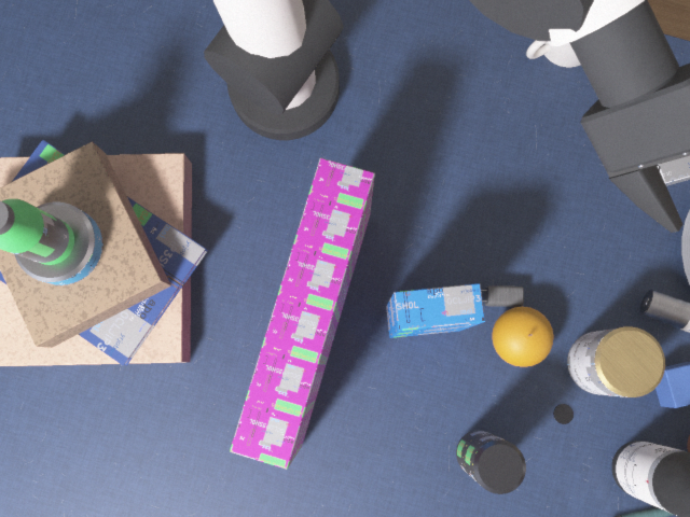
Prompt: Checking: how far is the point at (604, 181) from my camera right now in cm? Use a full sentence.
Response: Relative to the camera, the point at (604, 181) sits at a depth of 92.6 cm.

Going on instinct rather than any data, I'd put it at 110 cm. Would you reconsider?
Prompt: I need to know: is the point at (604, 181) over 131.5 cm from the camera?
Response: no

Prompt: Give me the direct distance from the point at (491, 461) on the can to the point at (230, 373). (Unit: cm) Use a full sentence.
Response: Measured in 3D, the distance from the point at (491, 461) on the can to the point at (230, 373) is 32.6 cm.

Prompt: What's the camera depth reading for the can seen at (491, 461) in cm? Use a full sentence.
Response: The can seen at (491, 461) is at a depth of 74.7 cm.

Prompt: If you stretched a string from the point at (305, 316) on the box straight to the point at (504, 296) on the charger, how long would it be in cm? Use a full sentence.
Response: In the real scene, the point at (305, 316) on the box and the point at (504, 296) on the charger are separated by 28.5 cm, point to point.

